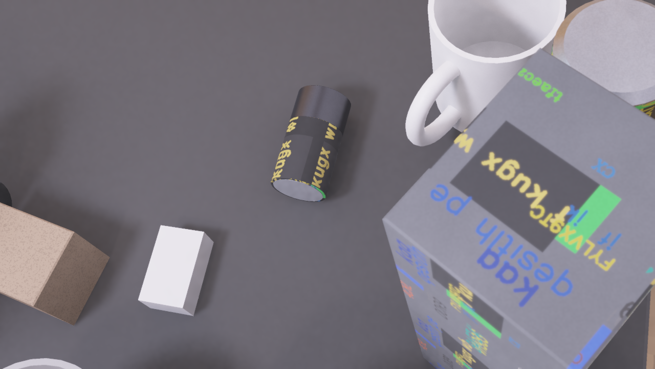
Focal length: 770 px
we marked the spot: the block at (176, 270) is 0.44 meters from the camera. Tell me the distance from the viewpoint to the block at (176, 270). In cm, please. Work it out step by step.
Depth ≈ 44.0 cm (given)
There's nothing to calculate: the depth is 44.0 cm.
